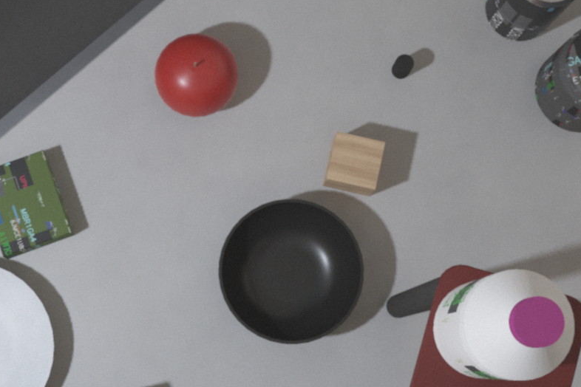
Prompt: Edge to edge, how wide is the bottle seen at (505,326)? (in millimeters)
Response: 67 mm

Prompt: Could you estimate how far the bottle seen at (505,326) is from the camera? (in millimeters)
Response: 740 mm

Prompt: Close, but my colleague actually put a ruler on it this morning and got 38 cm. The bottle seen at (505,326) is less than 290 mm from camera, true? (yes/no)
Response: No

